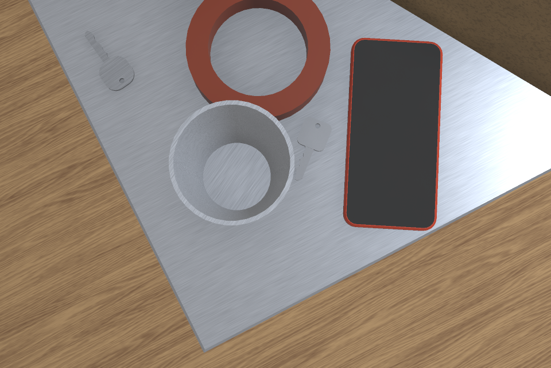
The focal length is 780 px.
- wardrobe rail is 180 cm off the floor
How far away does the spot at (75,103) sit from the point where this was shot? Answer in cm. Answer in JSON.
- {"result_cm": 134.7}
